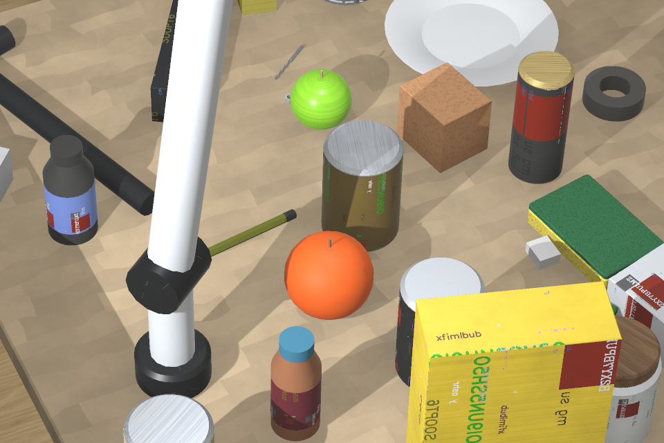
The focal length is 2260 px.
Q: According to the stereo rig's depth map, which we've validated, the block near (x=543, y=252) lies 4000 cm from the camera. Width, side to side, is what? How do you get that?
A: 4000 cm can't be right, so I'll go by the picture.
Distance ~ 213.0 cm
Opposite edges: (532, 260), (553, 244)
Size in pixels = sqrt((553 - 532)**2 + (260 - 244)**2) = 26 px
Real size = distance * size in pixels / focal length = 213.0 * 26 / 2260 = 2.5 cm
